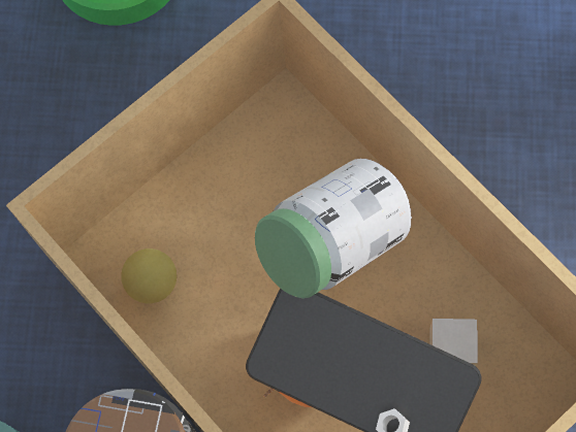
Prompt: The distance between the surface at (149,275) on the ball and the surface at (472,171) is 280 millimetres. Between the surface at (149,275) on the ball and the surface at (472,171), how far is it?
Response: 280 millimetres.

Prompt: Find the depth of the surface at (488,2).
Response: 1062 millimetres.

